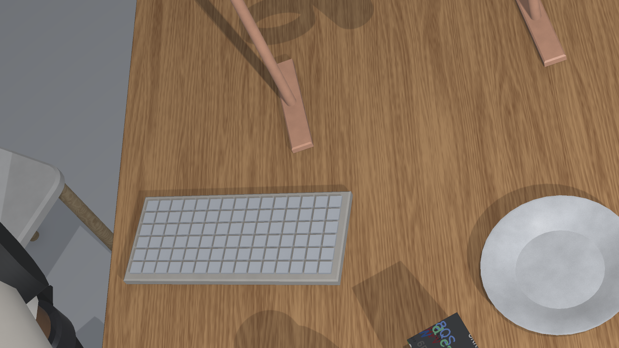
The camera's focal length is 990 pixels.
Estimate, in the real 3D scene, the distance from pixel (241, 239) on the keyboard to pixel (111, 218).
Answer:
About 113.8 cm
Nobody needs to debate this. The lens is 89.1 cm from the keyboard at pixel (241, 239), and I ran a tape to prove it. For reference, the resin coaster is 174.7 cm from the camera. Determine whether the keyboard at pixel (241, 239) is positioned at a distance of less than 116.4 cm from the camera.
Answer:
Yes
